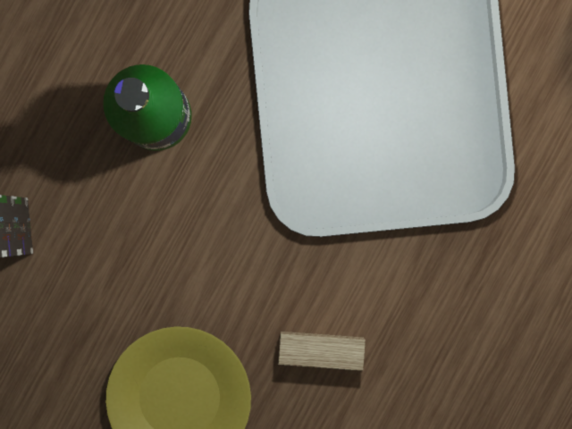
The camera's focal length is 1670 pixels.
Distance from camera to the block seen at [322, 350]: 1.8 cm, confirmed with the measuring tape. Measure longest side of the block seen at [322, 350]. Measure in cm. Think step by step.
1.8 cm can't be right, so I'll go by the picture.
Distance from the camera ~ 177.2 cm
Edges: (280, 347), (364, 354)
Span in pixels = sqrt((364 - 280)**2 + (354 - 347)**2) = 84 px
Actual span = distance from the camera * span in pixels / focal length = 177.2 * 84 / 1670 = 8.9 cm
